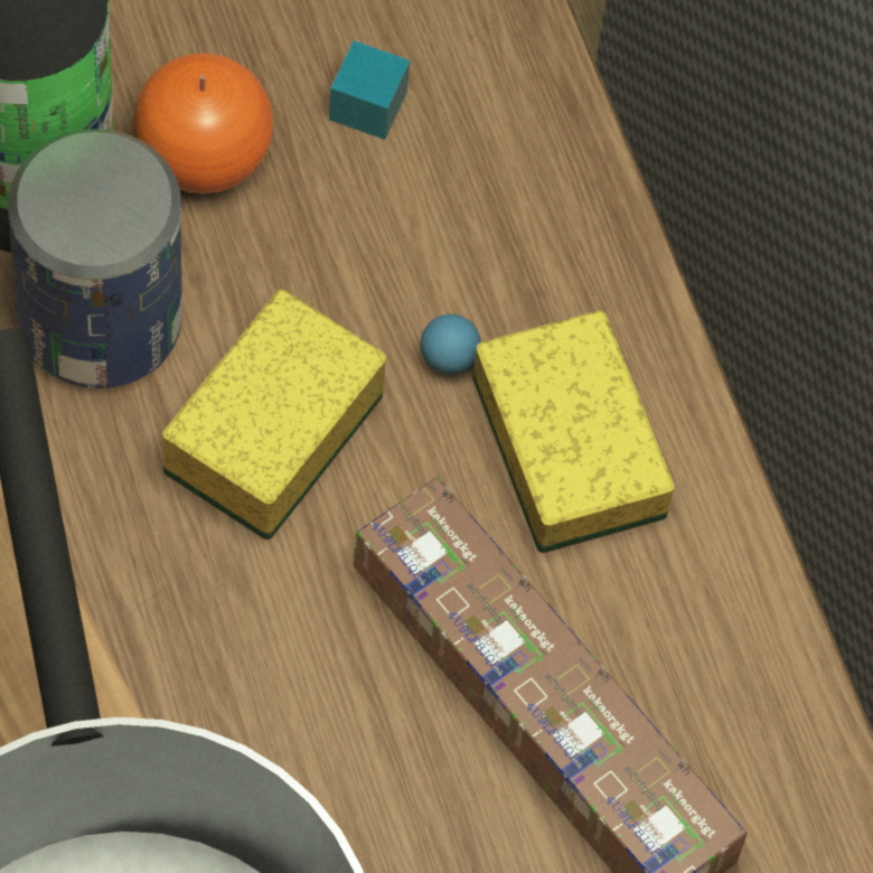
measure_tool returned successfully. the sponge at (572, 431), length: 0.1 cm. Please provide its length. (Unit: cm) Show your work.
0.1 cm can't be right, so I'll go by the picture.
Depth ≈ 171.3 cm
Opposite edges: (534, 328), (611, 533)
Size in the image = √((611 - 534)² + (533 - 328)²) = 219 px
Focal length ≈ 3900 px
True size = depth · size in the image / focal length = 171.3 · 219 / 3900 = 9.6 cm
